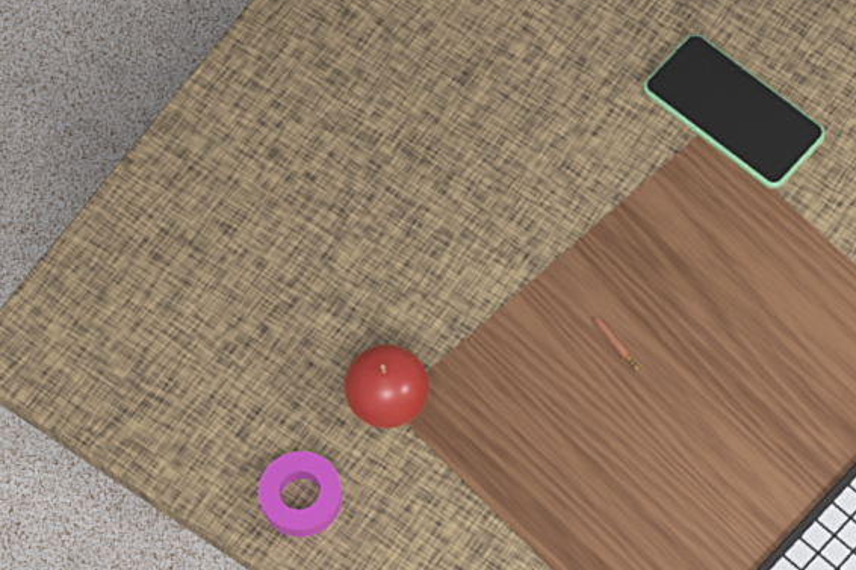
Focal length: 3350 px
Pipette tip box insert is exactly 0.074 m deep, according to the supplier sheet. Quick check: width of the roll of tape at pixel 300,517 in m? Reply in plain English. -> The width of the roll of tape at pixel 300,517 is 0.06 m.
